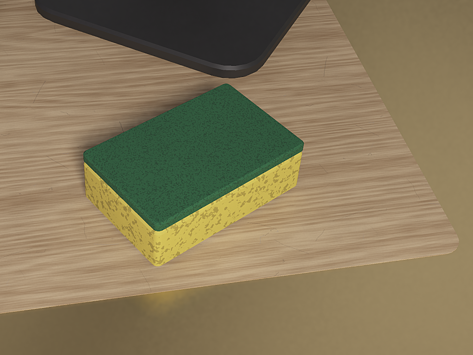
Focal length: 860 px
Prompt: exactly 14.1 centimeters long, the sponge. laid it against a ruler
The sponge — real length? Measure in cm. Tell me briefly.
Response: From what you told me, 14.1 centimeters.

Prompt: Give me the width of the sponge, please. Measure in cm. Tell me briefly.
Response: 9.5 centimeters wide.

